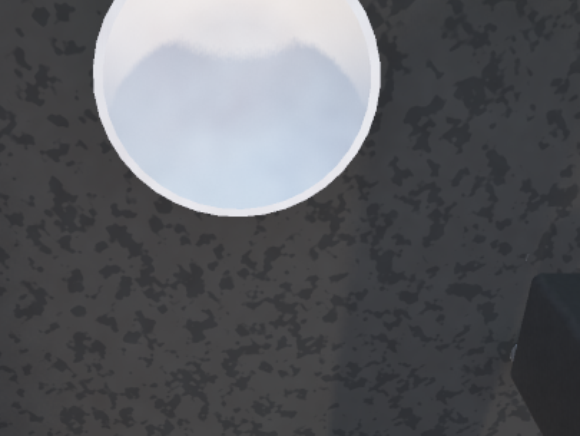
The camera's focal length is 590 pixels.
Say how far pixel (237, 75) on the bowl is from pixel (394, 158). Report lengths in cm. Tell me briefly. 7 centimeters
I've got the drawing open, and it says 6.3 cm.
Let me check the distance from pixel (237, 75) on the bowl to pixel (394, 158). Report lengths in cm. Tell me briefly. Based on your figure, 6.3 centimeters.
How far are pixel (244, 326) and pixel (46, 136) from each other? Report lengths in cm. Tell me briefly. It comes to 10.4 centimeters.
